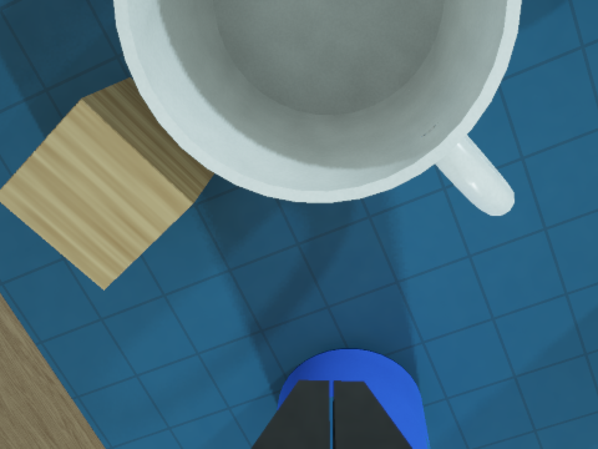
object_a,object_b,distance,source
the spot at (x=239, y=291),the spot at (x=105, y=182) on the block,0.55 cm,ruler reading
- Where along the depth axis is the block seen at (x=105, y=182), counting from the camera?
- 20.5 cm.
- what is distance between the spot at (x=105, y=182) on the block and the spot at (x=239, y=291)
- That 0.55 cm doesn't fit this picture. I'd estimate 8.6 cm.
